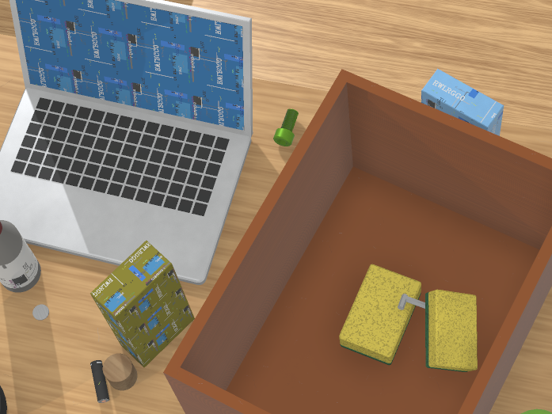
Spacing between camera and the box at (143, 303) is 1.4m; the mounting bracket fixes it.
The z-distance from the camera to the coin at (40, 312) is 1.56m.
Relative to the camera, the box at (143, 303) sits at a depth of 1.4m.
